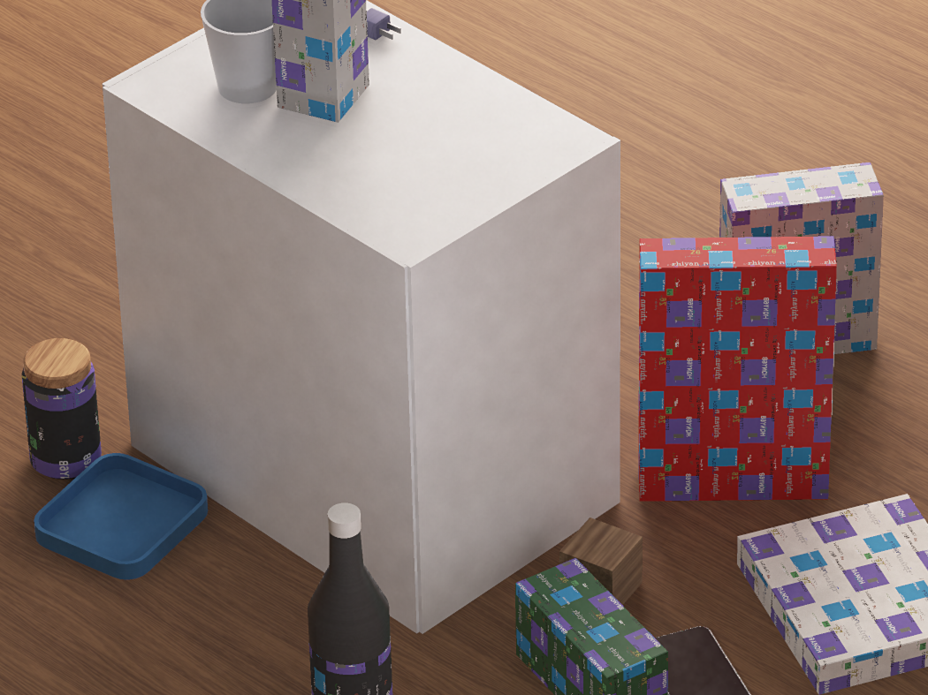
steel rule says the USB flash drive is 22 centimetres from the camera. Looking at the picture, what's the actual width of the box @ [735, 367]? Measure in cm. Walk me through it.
Distance ≈ 469.1 cm
Edges: (639, 368), (833, 369)
Apparent size = √((833 − 639)² + (369 − 368)²) = 194 px
Focal length ≈ 4740 px
True size = distance × apparent size / focal length = 469.1 × 194 / 4740 = 19.2 cm
